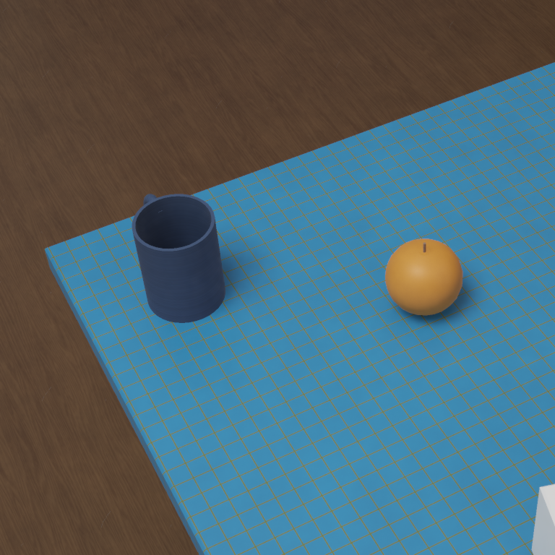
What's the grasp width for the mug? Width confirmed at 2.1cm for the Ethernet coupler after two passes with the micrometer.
6.9cm

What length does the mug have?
11.5cm

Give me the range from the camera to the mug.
110.4cm

